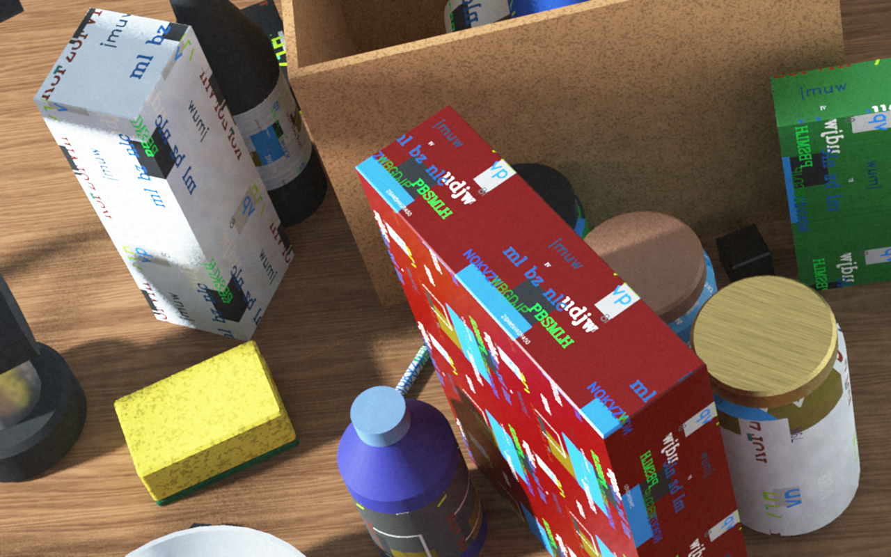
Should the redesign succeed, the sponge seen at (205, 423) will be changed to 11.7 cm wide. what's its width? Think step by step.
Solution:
Distance from the camera ≈ 128.5 cm
Edges: (131, 456), (278, 391)
Size in the image = √((278 − 131)² + (456 − 391)²) = 161 px
Focal length ≈ 2170 px
Actual size = distance from the camera × size in the image ÷ focal length = 128.5 × 161 ÷ 2170 = 9.5 cm
